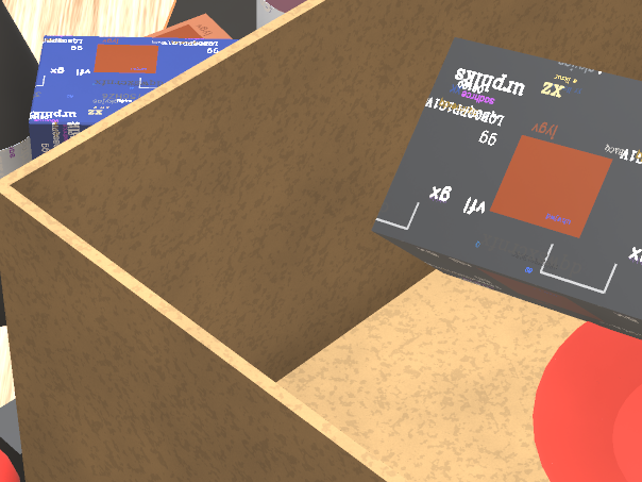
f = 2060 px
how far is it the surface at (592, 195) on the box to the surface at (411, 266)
around 226 mm
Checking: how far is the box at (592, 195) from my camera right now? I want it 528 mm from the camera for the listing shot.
around 850 mm
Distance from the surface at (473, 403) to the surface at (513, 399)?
around 20 mm
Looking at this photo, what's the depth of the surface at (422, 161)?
around 908 mm
